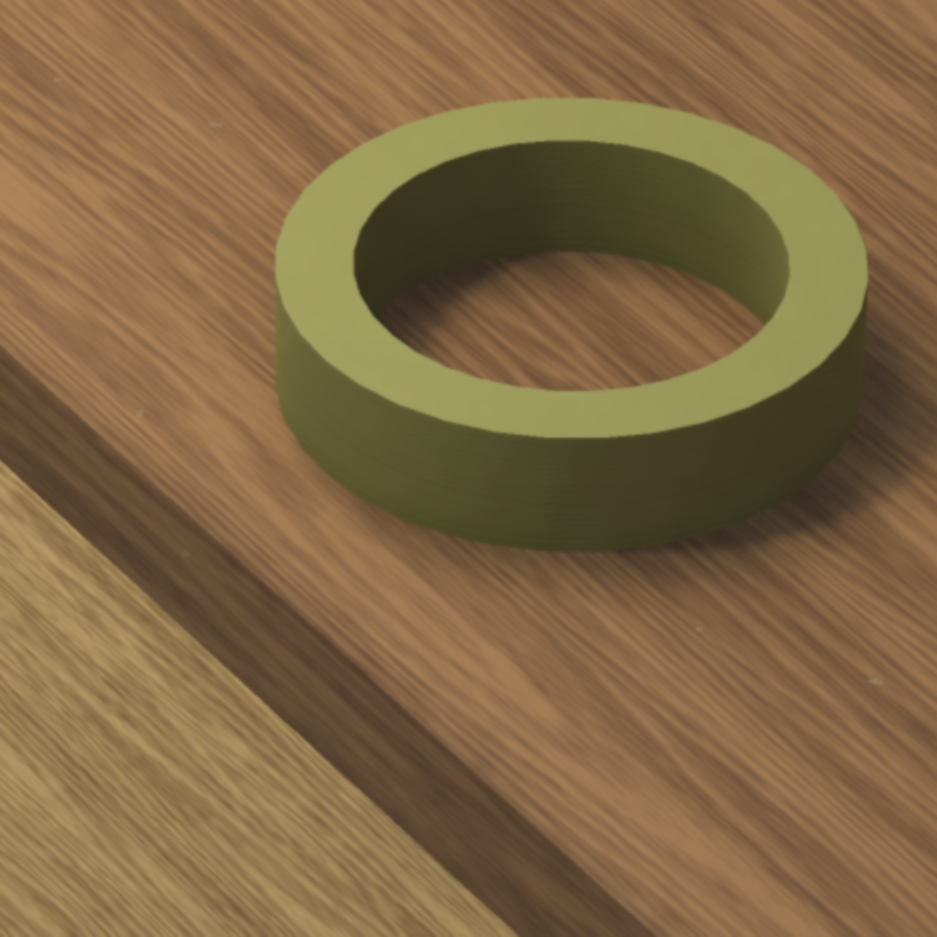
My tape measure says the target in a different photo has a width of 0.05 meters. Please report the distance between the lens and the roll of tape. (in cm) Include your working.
Real size ≈ 10.1 cm
Edge pixels: (275, 324), (864, 324)
Size in the image = 864 - 275 = 589 px
Focal length ≈ 8790 px
Depth = focal length * real size / size in the image = 8790 * 10.1 / 589 = 150.7 cm
